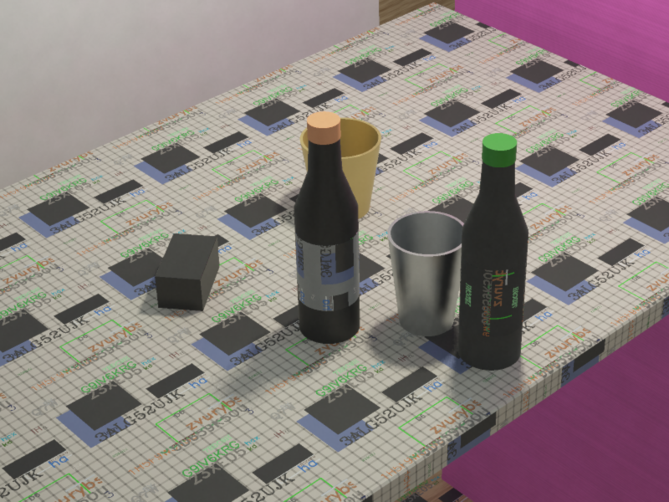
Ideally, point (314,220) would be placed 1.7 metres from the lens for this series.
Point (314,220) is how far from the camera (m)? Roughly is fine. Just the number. 1.3
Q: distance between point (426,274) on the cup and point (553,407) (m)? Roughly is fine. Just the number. 1
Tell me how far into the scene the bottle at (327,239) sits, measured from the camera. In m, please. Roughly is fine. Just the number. 1.3
